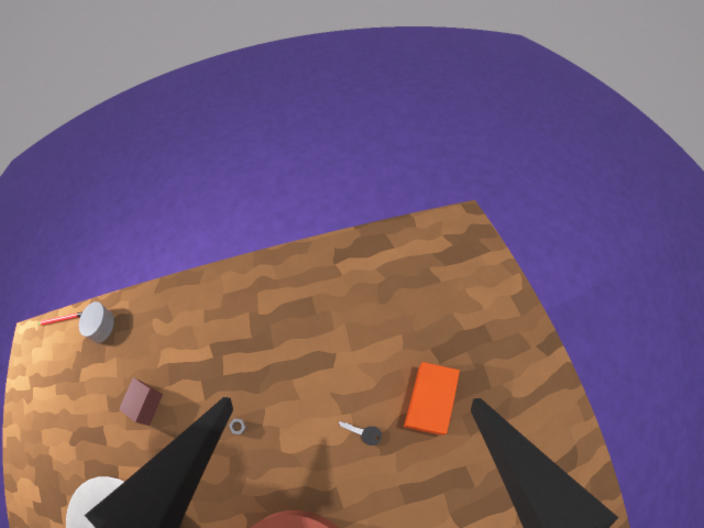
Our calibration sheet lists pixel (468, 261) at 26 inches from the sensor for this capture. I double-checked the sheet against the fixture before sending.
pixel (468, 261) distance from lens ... 26 inches.
